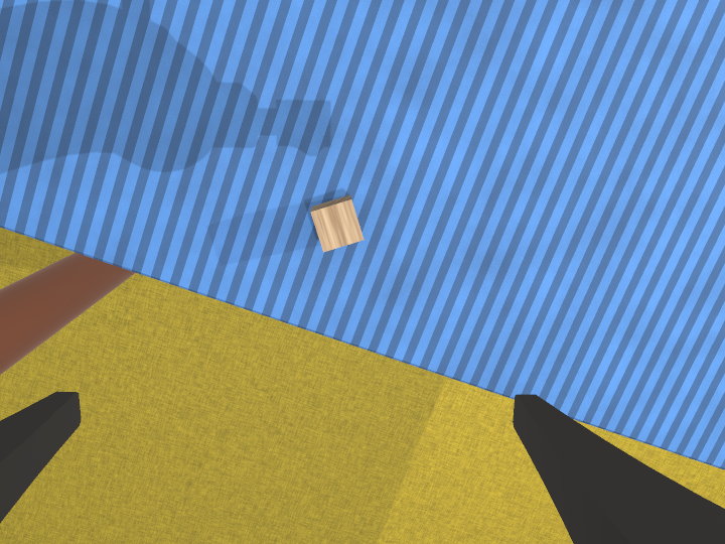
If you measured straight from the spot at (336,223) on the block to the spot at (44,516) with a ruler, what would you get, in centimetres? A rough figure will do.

Just about 132 cm.

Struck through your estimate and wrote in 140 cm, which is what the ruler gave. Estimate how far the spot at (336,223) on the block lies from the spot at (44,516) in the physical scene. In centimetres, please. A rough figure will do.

Straight line: 140 cm.

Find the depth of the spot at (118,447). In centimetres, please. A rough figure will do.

The camera is 145 cm from the spot at (118,447).

